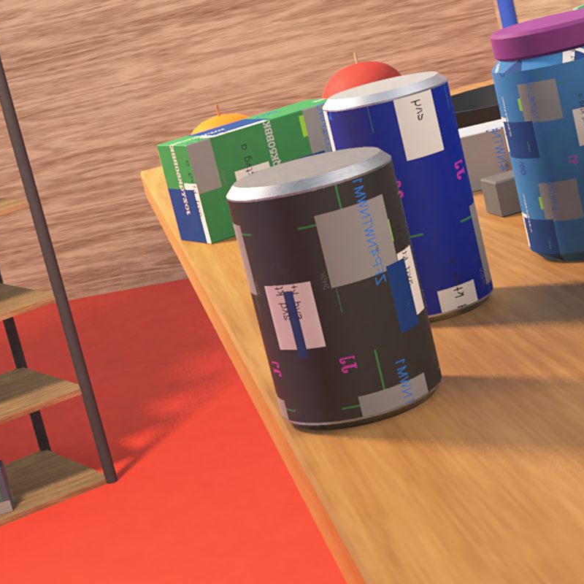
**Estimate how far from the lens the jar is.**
34.8 inches

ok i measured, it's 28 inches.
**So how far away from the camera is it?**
28 inches

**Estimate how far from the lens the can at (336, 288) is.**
22 inches

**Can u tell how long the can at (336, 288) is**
3.9 inches

